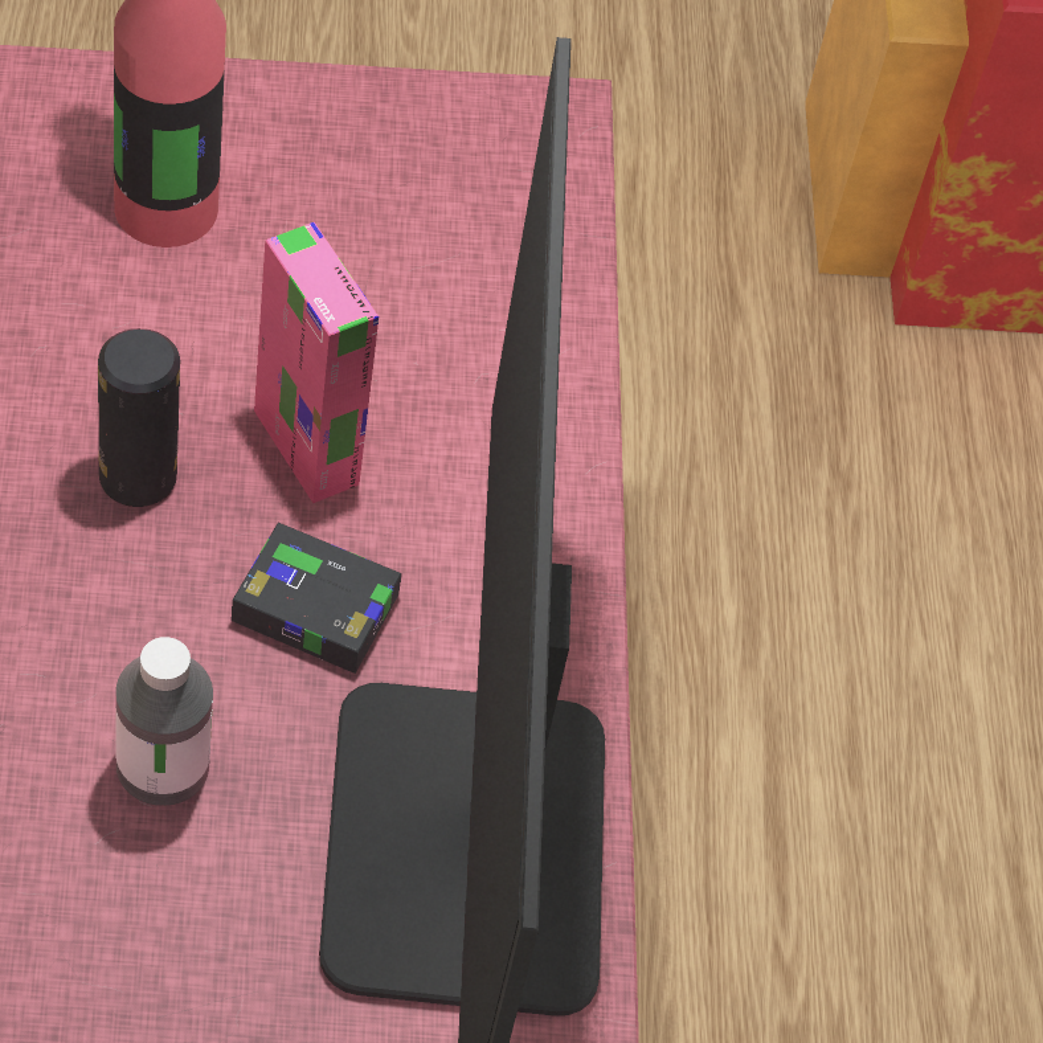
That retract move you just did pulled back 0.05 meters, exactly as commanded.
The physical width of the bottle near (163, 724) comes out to 0.06 meters.
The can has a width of 0.05 meters.
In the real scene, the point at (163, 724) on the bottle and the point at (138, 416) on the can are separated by 0.23 meters, point to point.
